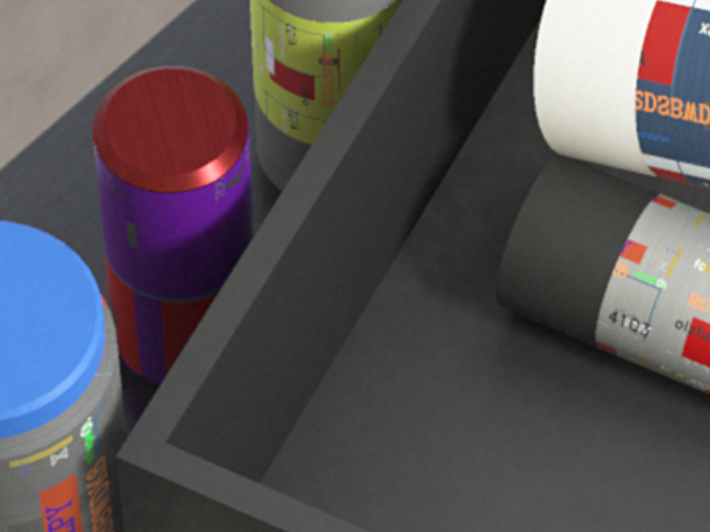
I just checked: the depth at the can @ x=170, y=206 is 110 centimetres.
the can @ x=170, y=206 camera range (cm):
110
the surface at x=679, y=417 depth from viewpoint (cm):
117
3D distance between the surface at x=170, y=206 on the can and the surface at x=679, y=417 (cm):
17
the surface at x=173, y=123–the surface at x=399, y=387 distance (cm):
12
